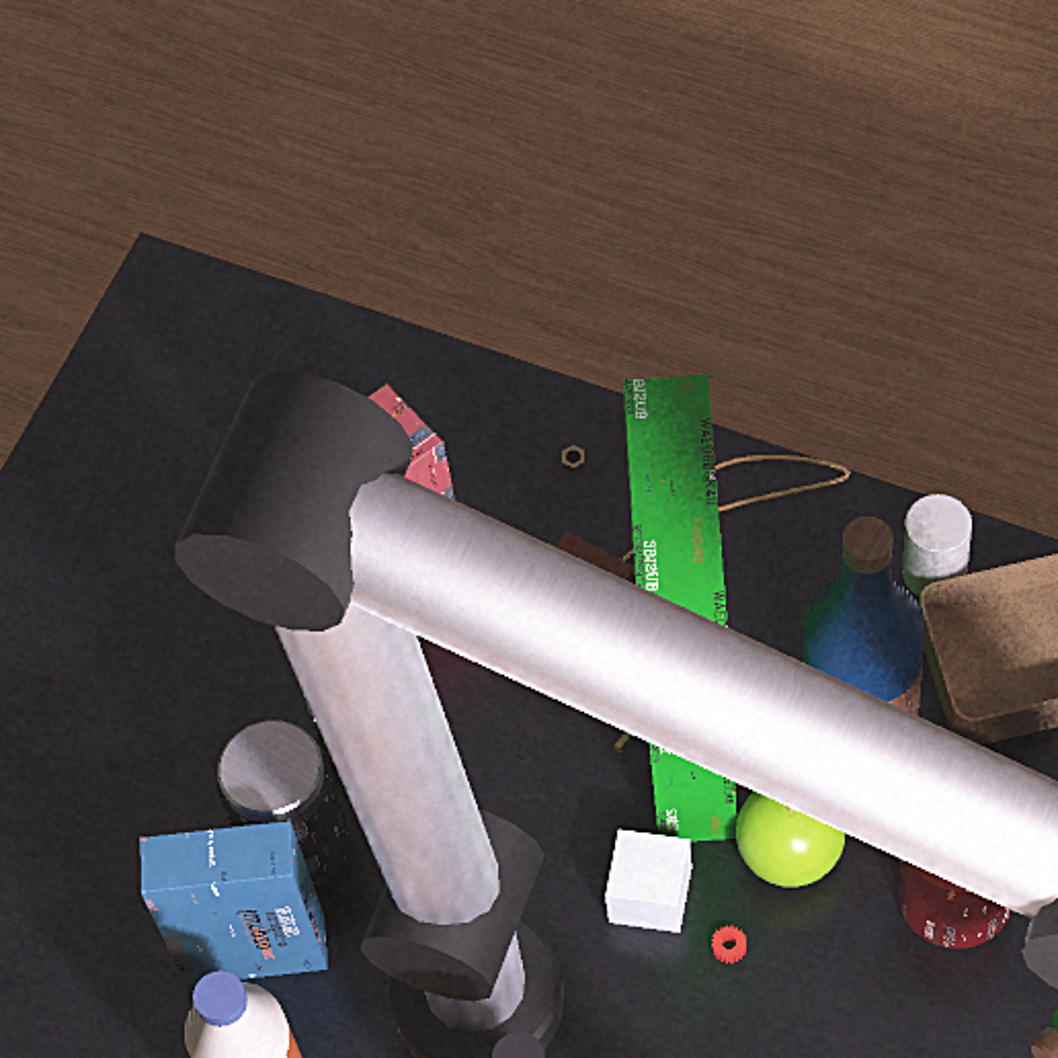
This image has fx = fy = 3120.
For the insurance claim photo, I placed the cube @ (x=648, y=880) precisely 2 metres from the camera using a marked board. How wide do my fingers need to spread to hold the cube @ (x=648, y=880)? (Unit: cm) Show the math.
Distance from the camera = 200.0 cm (given)
Endpoints: (610, 875), (687, 886)
Apparent size = √((687 - 610)² + (886 - 875)²) = 78 px
True size = distance from the camera × apparent size / focal length = 200.0 × 78 / 3120 = 5.0 cm
